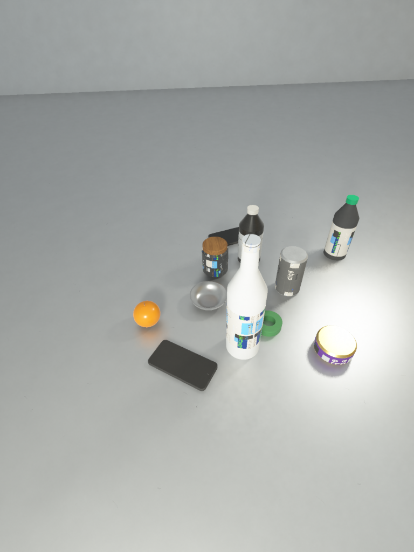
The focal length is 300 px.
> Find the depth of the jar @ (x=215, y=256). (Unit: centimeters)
approximately 81.1 centimeters
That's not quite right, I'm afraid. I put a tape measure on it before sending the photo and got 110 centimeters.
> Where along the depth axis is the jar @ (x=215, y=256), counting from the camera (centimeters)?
110 centimeters
